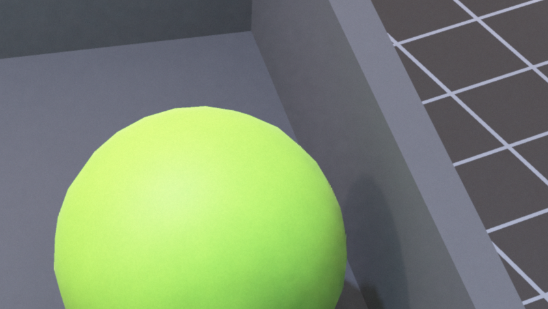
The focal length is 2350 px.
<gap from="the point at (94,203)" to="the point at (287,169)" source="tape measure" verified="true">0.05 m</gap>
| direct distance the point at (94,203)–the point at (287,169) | 0.05 m |
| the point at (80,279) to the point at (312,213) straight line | 0.061 m |
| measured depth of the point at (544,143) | 0.733 m |
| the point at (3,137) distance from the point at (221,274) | 0.159 m |
